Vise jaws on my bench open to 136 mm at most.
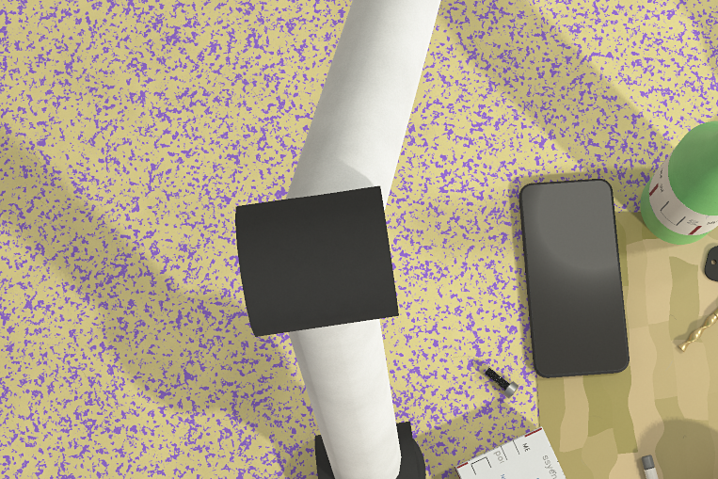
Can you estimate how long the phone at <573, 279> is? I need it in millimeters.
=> 146 mm
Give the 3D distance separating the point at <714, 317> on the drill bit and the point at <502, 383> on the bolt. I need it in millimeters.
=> 167 mm
